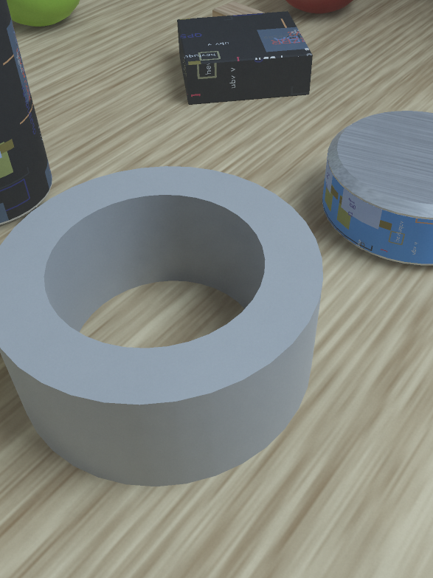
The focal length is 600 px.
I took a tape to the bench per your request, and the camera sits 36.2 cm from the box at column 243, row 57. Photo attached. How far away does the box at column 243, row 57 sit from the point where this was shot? You said it's 36.2 cm.
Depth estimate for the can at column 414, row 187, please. The camera is 25.4 cm from the can at column 414, row 187.
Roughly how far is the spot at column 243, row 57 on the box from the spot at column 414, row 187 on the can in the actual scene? 16.1 cm
